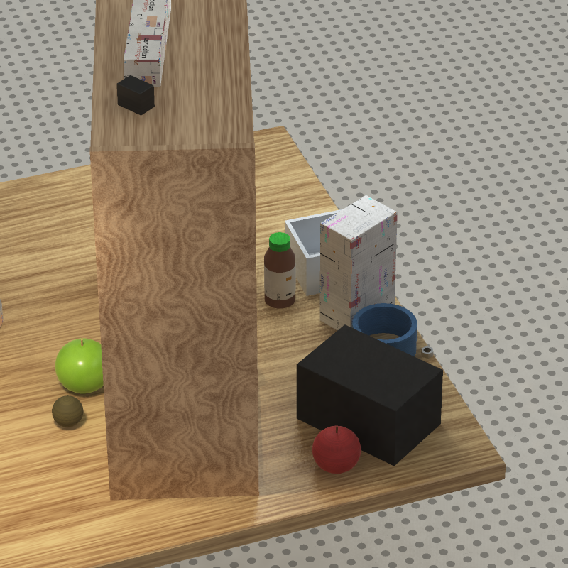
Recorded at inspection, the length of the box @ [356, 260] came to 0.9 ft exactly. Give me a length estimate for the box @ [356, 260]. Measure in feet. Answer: 0.9 ft
